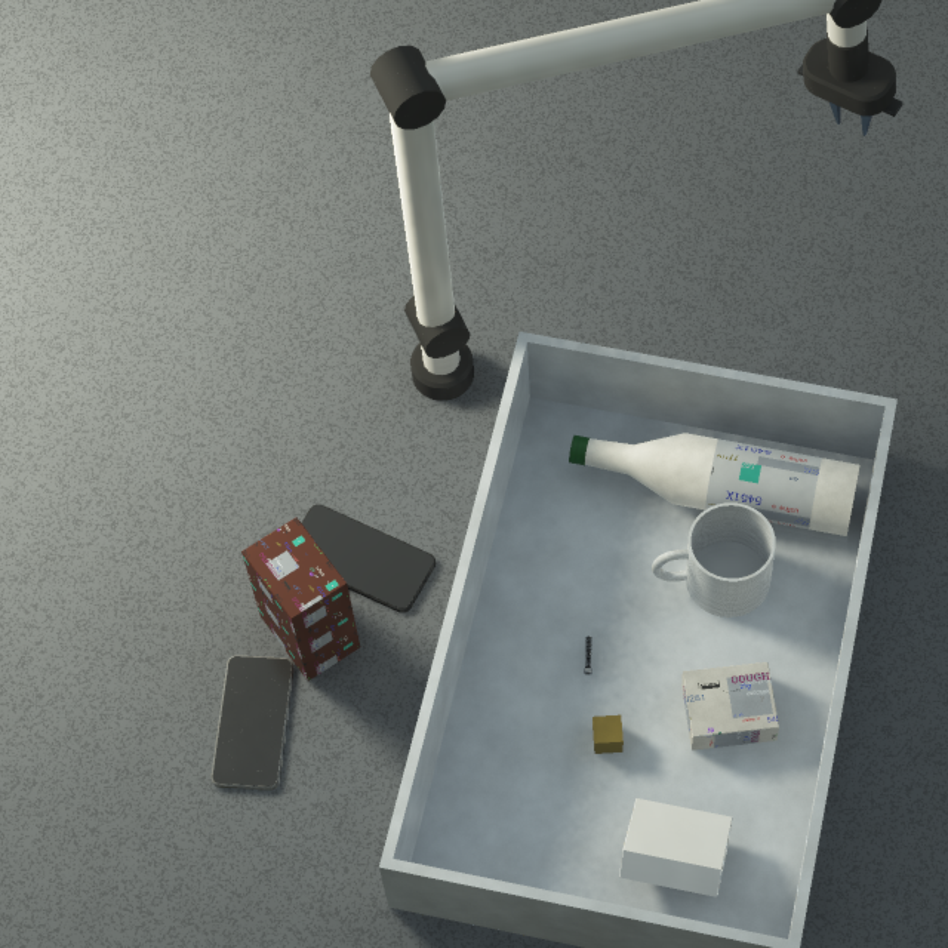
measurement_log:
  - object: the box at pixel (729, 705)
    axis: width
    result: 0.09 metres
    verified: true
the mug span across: 0.11 metres
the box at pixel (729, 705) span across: 0.09 metres
